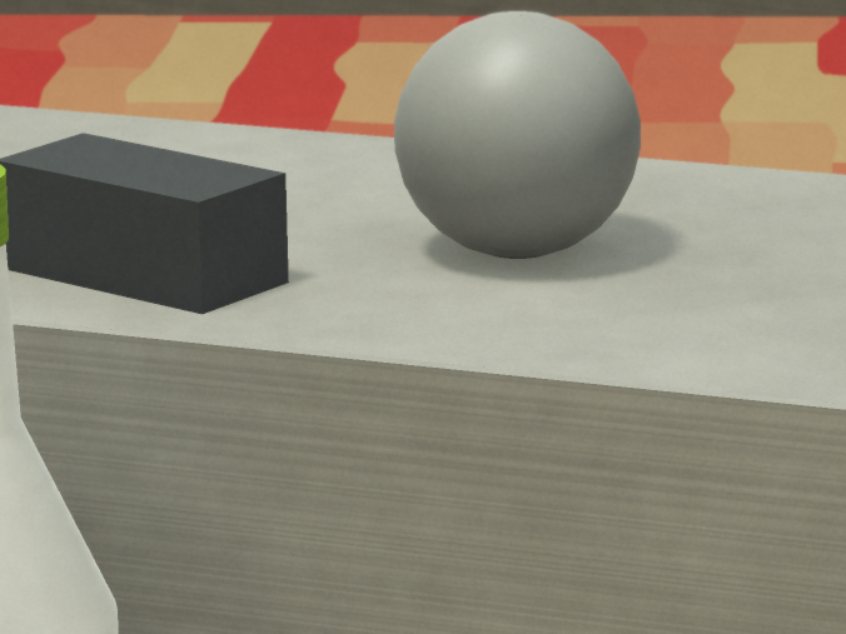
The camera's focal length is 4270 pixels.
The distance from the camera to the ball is 112 centimeters.
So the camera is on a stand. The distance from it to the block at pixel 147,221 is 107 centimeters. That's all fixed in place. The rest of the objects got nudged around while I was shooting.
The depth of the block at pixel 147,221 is 107 centimeters.
